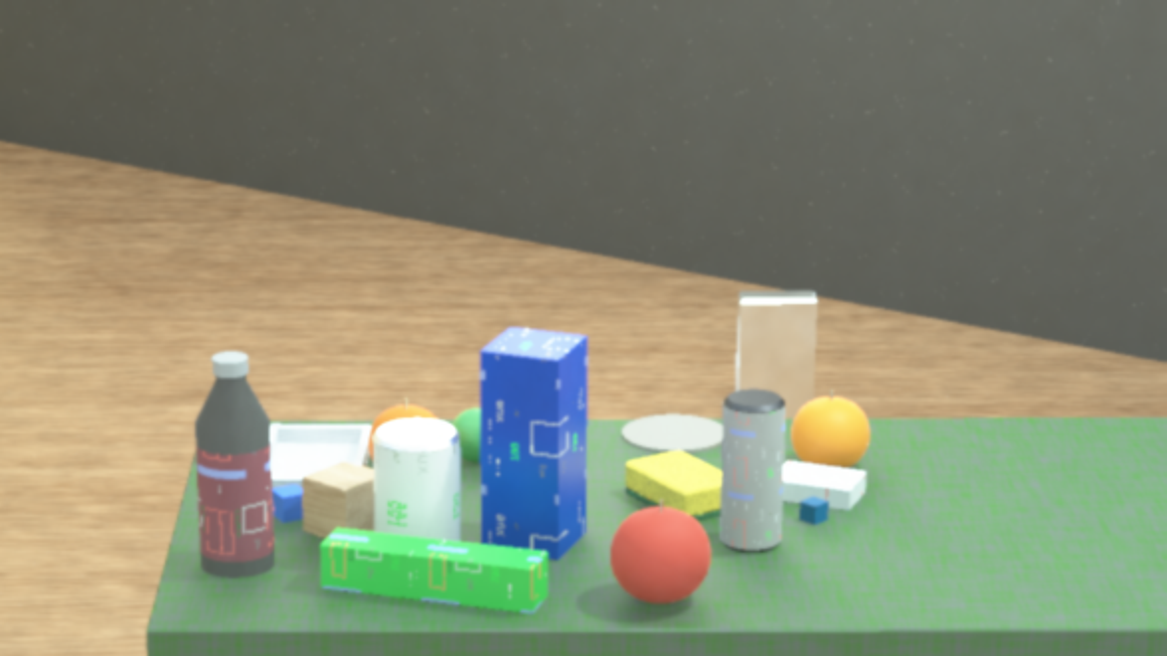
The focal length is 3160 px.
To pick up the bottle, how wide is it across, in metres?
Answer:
0.06 metres
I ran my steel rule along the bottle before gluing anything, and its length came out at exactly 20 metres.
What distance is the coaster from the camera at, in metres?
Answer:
3 metres
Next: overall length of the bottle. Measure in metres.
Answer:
Roughly 0.19 metres. The 20 metres figure must have the wrong number or unit.
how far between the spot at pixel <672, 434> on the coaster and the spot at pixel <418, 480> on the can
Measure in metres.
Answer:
0.4 metres
